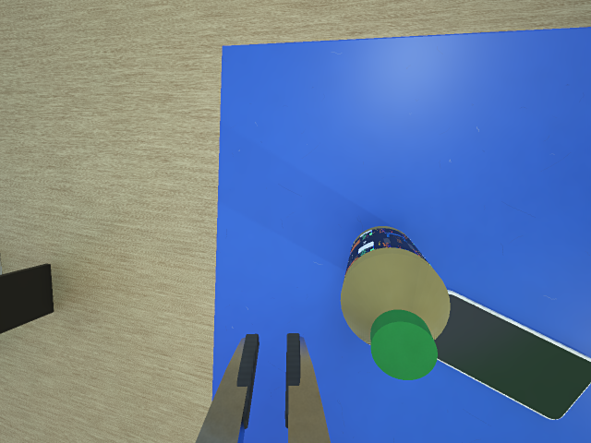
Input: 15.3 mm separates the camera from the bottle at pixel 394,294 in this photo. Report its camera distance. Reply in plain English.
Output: Roughly 15.3 centimeters. The 15.3 mm figure must have the wrong number or unit.
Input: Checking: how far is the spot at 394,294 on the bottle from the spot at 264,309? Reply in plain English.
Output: Just about 22.5 centimeters.
